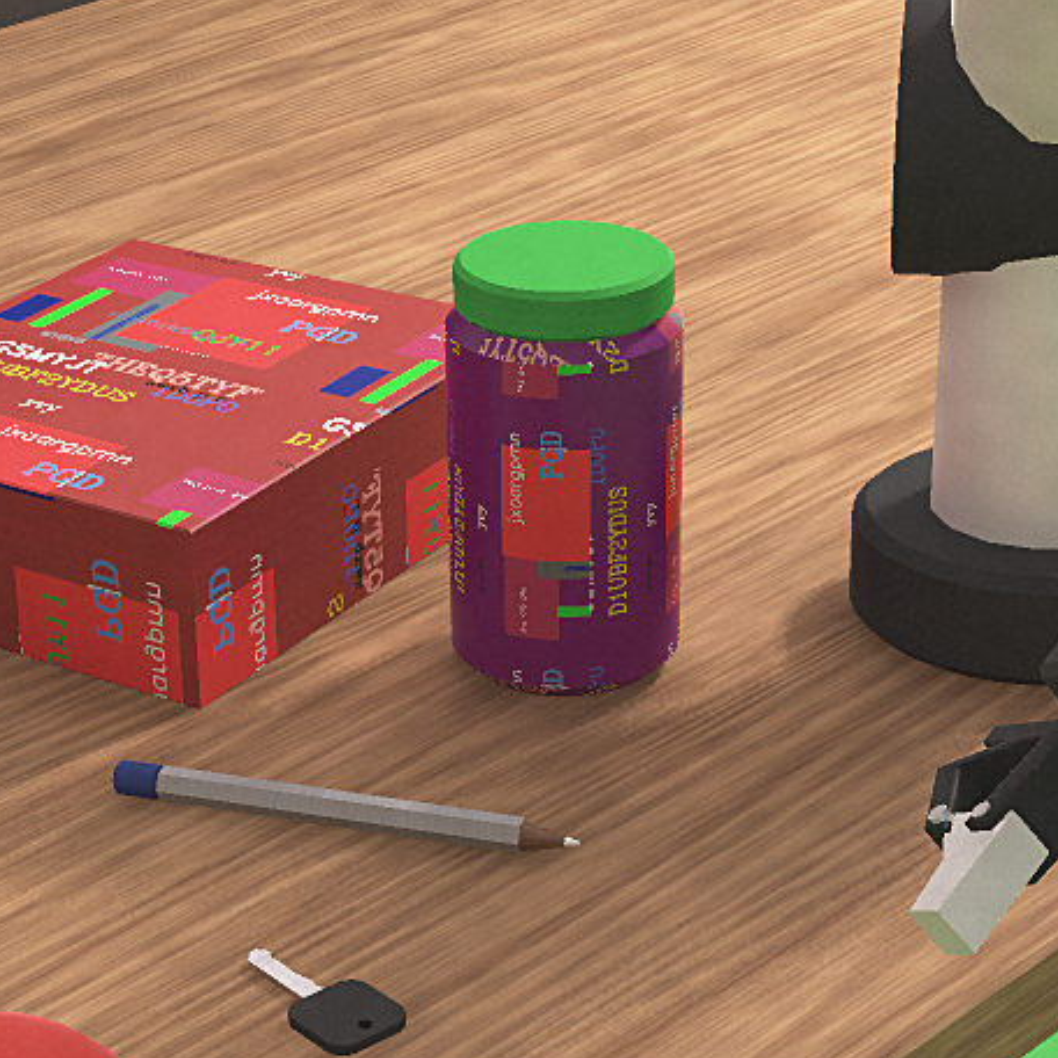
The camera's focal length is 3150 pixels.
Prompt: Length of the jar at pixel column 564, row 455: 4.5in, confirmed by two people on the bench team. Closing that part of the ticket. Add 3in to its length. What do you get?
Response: 7.5in

